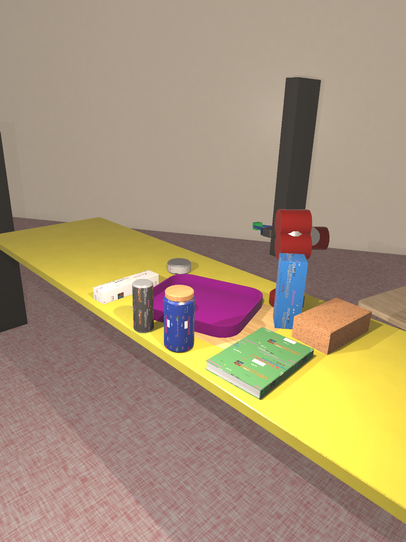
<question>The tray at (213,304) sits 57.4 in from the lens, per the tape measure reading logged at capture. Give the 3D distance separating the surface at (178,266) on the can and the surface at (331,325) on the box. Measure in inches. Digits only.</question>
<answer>27.8</answer>
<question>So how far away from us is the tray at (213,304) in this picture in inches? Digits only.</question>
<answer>57.4</answer>
